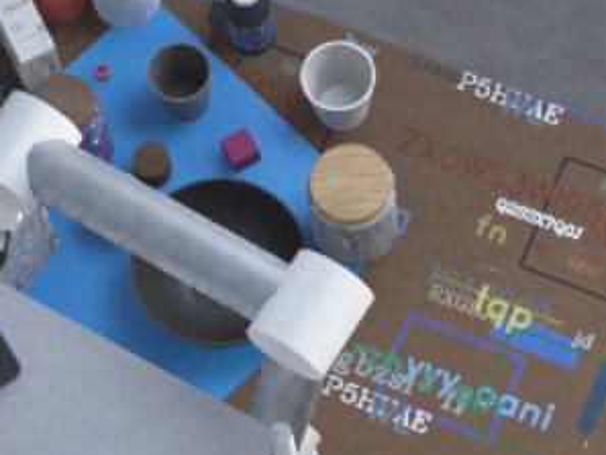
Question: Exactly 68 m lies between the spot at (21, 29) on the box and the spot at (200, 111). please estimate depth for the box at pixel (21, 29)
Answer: 3.19 m

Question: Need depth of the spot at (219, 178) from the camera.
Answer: 3.23 m

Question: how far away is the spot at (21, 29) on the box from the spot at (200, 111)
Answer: 68 m can't be right. It looks like about 0.23 m.

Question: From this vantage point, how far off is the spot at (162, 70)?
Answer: 3.3 m

